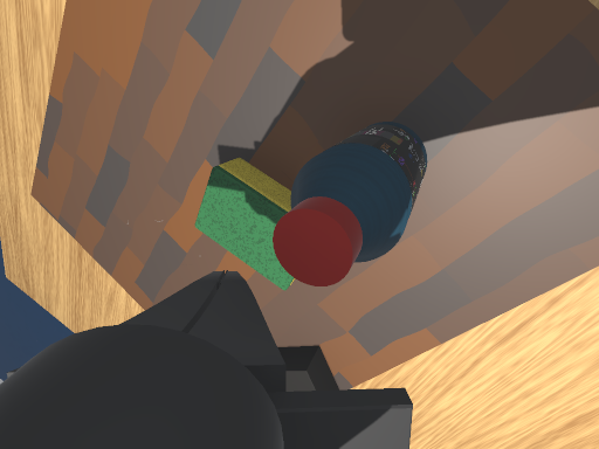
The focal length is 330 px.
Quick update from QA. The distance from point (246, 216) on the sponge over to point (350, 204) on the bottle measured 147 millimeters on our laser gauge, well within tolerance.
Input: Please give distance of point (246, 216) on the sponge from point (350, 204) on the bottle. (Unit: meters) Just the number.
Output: 0.147
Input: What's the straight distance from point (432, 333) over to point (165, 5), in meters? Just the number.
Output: 0.342
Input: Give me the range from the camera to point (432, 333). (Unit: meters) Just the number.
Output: 0.275
